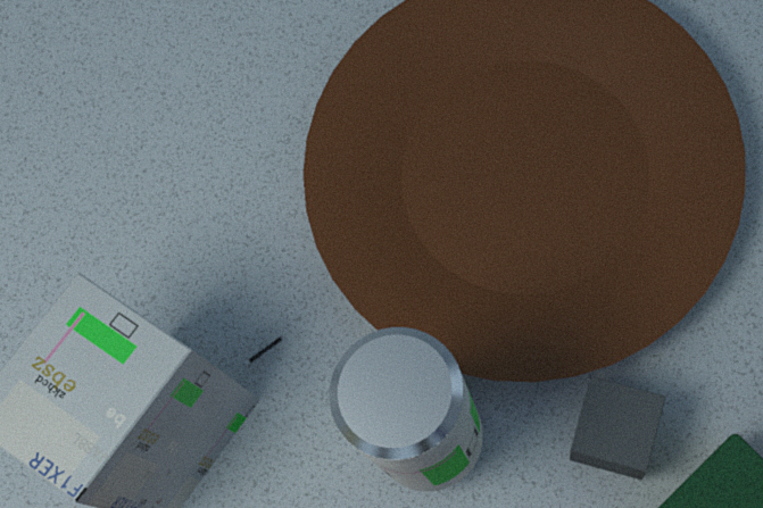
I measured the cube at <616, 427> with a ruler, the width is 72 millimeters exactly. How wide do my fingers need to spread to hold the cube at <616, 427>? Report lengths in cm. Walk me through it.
Actual size ≈ 7.2 cm (your figure)
Answer: 7.2 cm
